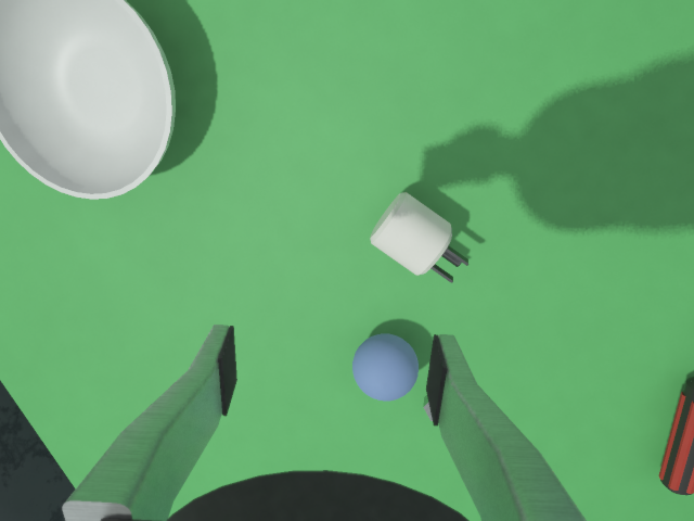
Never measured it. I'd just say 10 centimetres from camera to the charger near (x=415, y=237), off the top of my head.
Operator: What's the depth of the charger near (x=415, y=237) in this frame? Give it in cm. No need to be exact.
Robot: Depth: 26 centimetres.
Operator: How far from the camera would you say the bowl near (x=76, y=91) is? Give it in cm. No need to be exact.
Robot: Its depth is about 29 centimetres.
